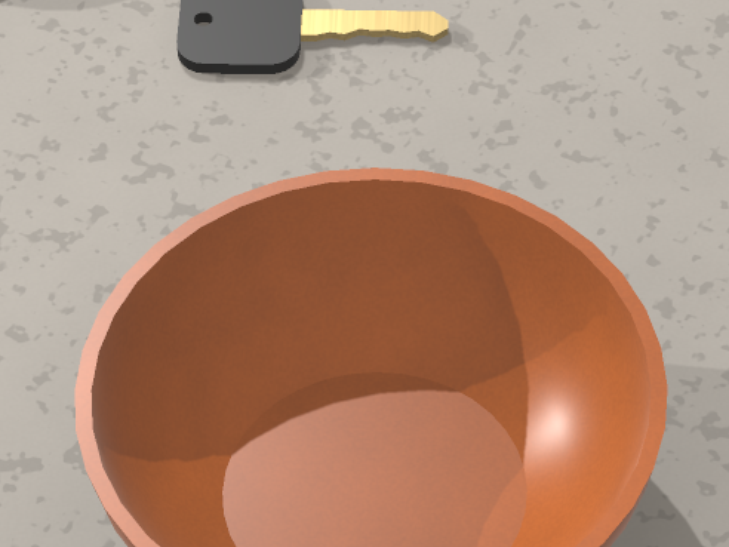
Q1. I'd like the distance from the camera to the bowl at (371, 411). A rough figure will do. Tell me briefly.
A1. The bowl at (371, 411) sits 68 cm from the camera.

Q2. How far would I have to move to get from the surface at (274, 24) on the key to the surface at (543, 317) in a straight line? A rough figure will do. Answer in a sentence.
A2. The 3D distance between the surface at (274, 24) on the key and the surface at (543, 317) comes to 11 cm.

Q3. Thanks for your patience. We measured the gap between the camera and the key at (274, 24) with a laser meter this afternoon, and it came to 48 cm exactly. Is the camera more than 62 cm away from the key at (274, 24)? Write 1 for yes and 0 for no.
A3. 0

